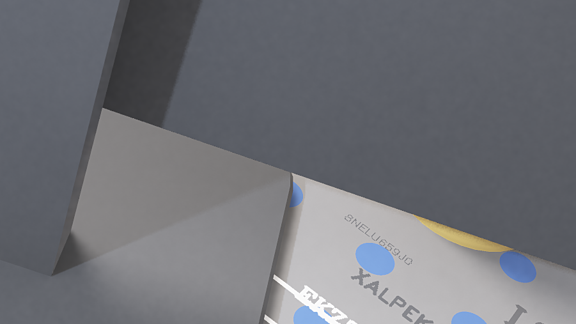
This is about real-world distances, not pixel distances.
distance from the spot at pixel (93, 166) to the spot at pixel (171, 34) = 11 centimeters
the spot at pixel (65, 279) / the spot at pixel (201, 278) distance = 5 centimeters
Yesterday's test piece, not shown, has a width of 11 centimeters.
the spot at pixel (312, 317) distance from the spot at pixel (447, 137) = 11 centimeters
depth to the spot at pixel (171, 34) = 36 centimeters
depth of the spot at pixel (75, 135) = 36 centimeters
